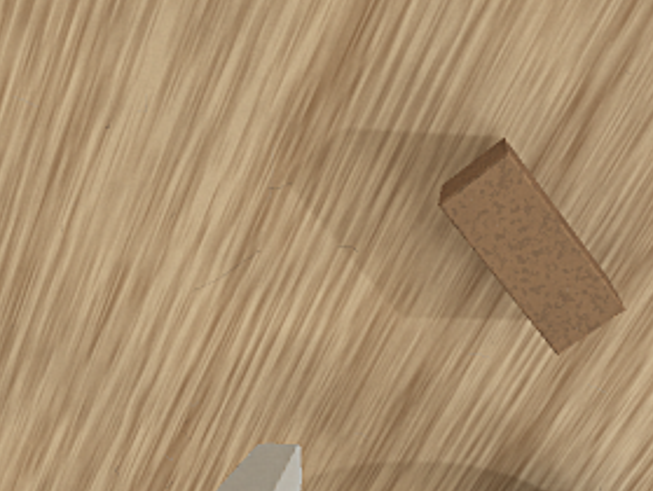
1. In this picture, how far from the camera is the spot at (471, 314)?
I'd say 29 centimetres.
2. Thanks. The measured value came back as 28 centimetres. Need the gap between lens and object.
That's 28 centimetres.
